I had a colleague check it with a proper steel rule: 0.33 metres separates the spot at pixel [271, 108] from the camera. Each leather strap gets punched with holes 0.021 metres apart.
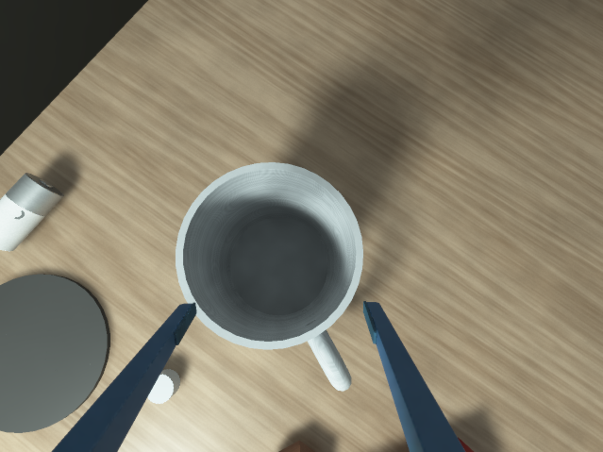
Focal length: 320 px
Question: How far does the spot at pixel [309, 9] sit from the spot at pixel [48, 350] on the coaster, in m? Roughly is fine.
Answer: About 0.43 metres

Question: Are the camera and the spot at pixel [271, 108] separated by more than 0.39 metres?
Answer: No

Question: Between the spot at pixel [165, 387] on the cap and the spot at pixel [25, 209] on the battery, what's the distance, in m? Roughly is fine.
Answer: About 0.2 metres

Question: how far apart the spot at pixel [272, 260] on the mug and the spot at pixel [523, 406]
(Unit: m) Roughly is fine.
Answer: About 0.26 metres

